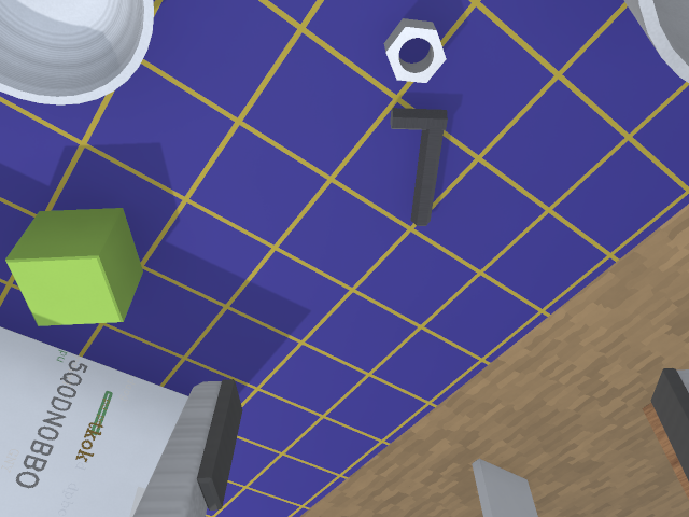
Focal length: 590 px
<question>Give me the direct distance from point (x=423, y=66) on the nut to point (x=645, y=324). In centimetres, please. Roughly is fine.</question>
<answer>167</answer>
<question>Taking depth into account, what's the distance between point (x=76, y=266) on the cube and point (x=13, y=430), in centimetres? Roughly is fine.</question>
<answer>9</answer>
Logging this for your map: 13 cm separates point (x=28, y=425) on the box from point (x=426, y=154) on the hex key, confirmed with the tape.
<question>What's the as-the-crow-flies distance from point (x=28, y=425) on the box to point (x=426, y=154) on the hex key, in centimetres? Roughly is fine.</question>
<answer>13</answer>
